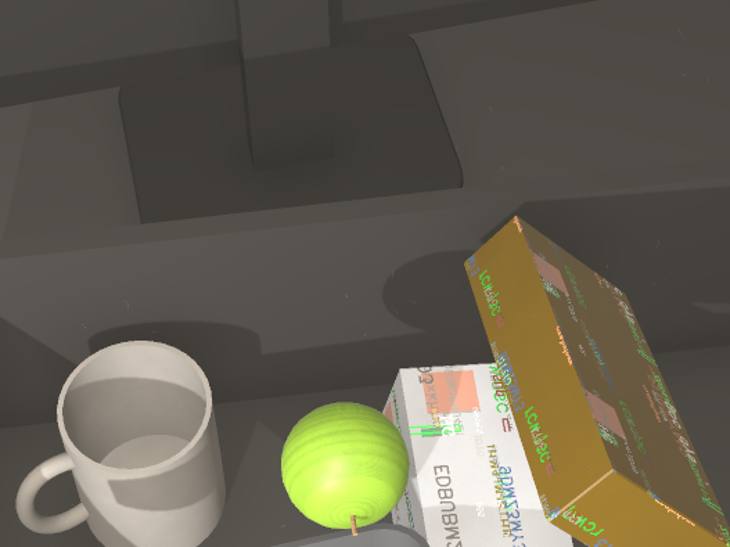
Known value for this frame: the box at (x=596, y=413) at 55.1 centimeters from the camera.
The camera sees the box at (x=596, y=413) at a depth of 55.1 centimeters.
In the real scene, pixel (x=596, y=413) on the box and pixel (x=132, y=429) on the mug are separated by 24.5 centimeters, point to point.
